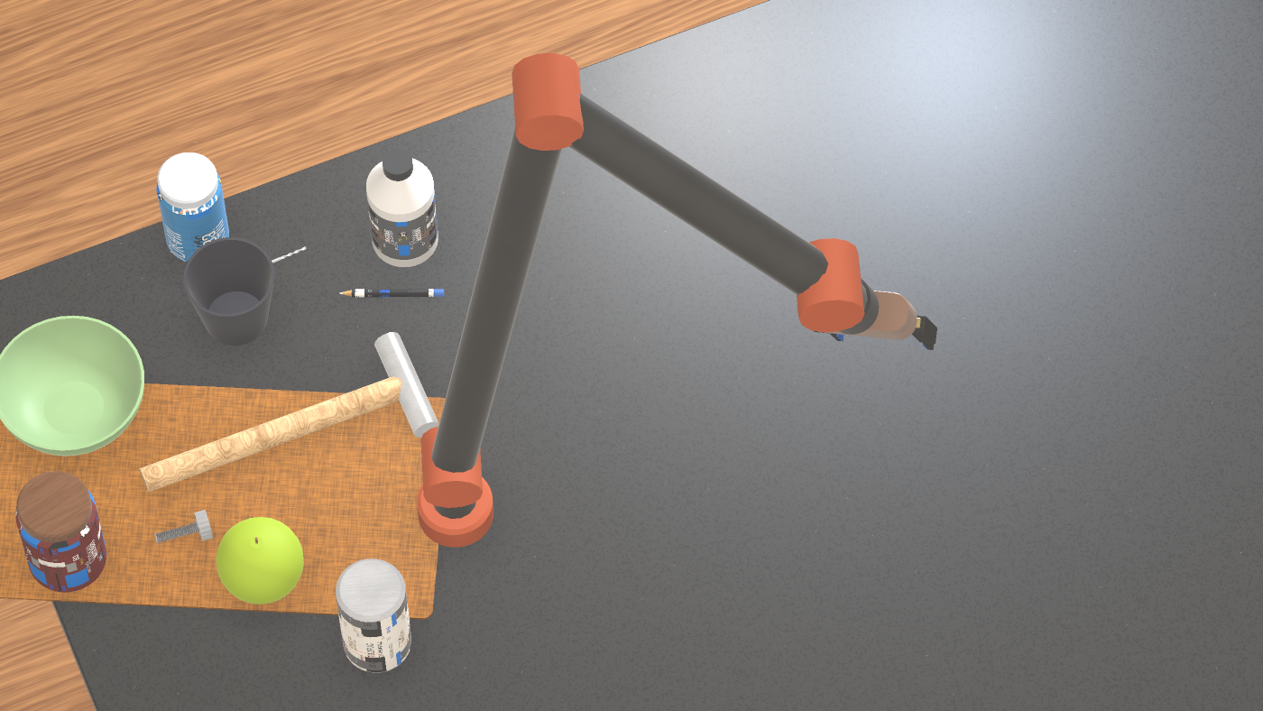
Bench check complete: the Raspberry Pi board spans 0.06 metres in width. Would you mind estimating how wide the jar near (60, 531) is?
roughly 0.08 metres

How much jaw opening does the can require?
Looks like 0.06 metres.

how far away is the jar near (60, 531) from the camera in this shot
I'd say 4.25 metres.

